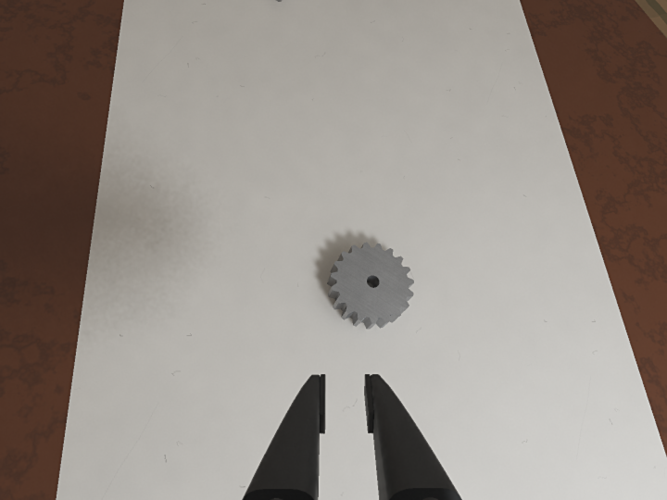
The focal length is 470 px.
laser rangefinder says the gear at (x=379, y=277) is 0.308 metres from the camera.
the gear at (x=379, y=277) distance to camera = 0.308 metres
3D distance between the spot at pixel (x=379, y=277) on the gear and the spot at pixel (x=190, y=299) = 0.123 metres
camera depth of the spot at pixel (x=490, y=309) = 0.33 metres
